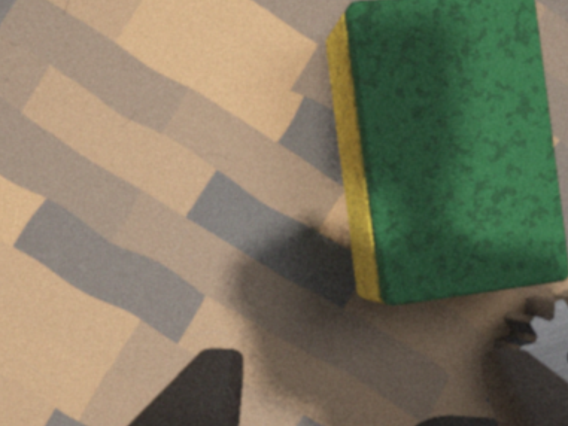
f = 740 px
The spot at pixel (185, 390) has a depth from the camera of 3.5 in.
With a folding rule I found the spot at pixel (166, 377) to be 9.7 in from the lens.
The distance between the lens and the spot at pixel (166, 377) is 9.7 in.
